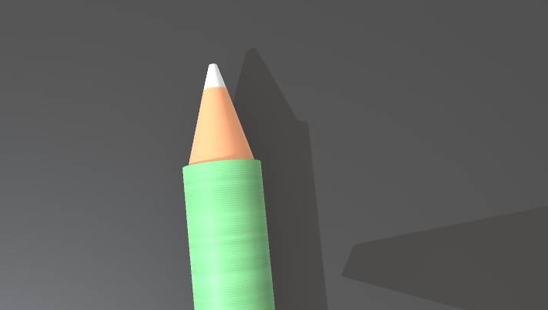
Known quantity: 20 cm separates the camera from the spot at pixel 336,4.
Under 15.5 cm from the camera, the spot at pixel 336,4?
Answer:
nope
